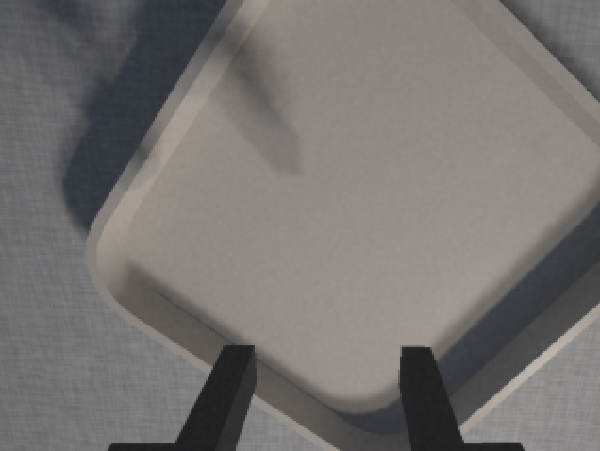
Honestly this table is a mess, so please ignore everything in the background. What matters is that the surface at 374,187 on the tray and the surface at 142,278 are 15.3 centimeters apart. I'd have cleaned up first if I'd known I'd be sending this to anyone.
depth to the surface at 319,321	26.9 centimeters.
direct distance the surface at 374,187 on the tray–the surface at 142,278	15.3 centimeters.
